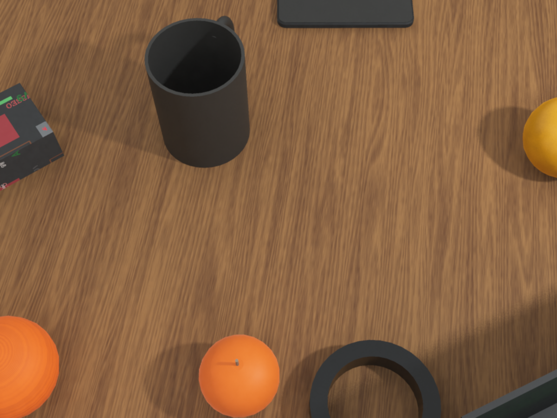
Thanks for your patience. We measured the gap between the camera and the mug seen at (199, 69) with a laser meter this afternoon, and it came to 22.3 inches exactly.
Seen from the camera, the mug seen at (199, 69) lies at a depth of 22.3 inches.
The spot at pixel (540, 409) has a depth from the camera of 18.4 inches.
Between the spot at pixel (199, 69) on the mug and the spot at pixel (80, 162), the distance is 4.4 inches.
